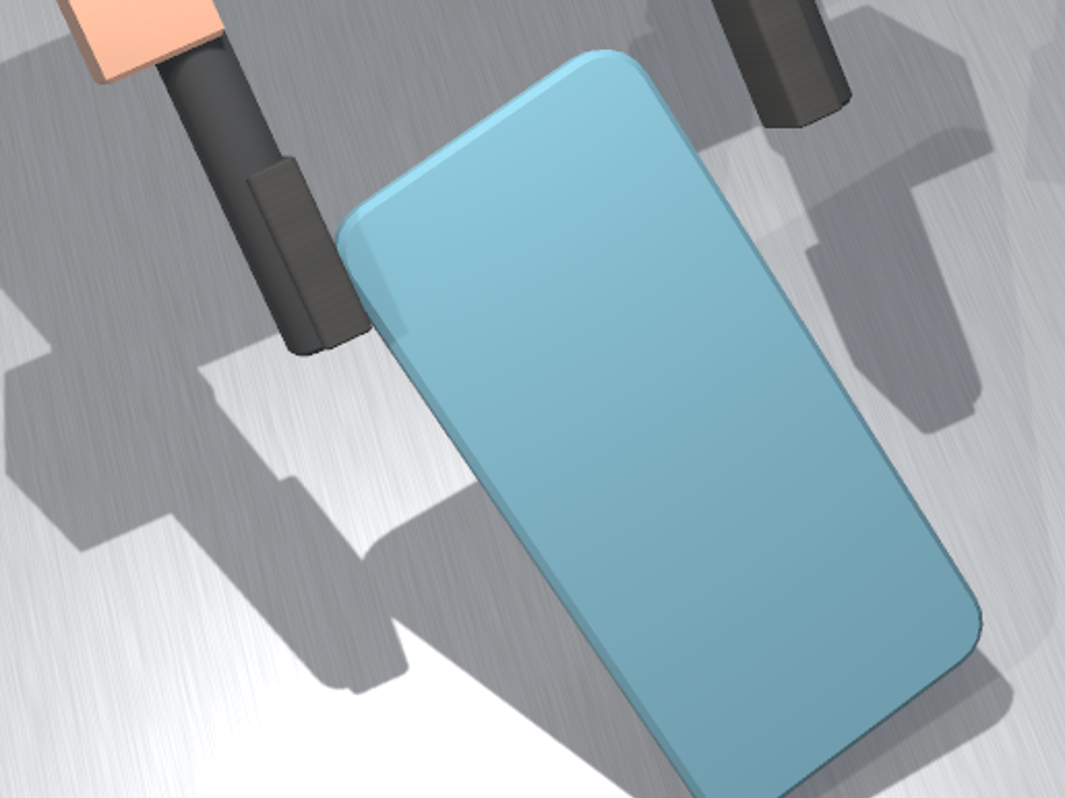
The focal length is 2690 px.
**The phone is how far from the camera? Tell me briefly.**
Relative to the camera, the phone sits at a depth of 0.539 metres.

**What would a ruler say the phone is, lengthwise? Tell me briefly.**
The longest visible dimension of the phone is 0.15 metres.

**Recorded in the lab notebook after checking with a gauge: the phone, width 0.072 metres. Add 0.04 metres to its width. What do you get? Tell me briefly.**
That would be 0.112 metres.

